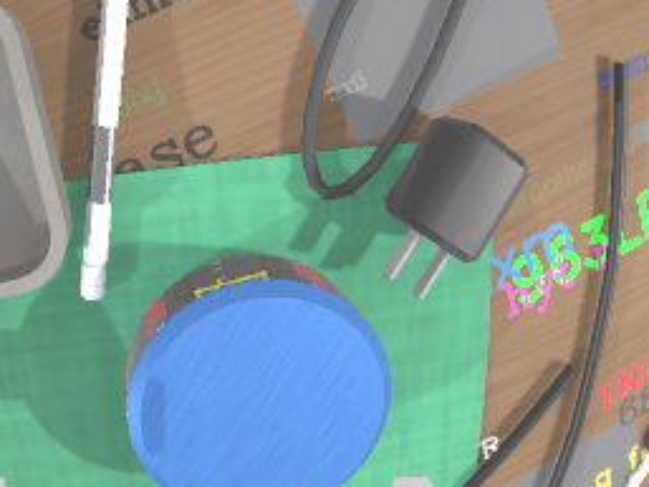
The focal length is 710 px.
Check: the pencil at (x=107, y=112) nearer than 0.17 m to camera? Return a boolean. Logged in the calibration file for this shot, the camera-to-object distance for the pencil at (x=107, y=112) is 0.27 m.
False
